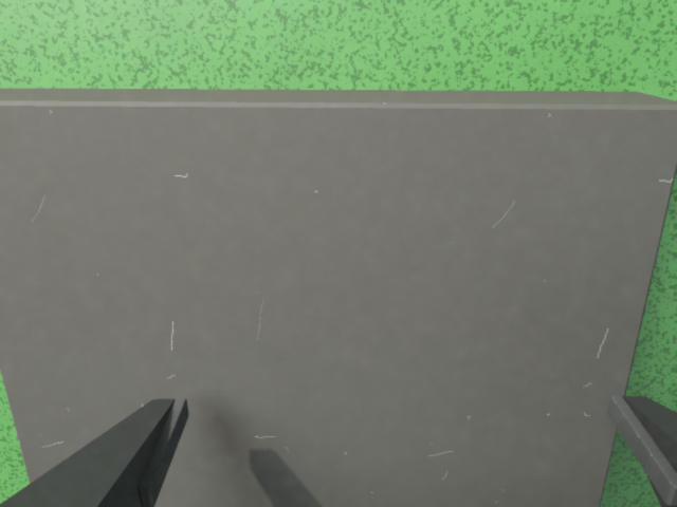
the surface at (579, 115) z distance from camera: 105 mm.
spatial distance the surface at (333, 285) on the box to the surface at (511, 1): 71 mm.
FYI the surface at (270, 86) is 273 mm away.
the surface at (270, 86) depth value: 273 mm.
